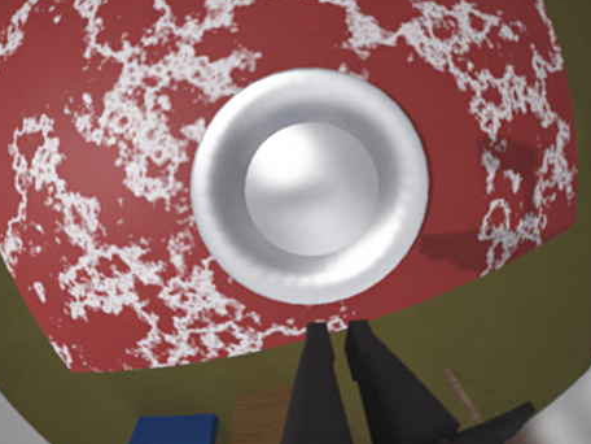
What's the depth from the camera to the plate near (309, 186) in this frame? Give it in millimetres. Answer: 249
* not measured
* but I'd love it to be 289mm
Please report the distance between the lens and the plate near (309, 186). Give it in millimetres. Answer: 249
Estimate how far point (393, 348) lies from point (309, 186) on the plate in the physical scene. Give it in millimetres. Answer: 1607
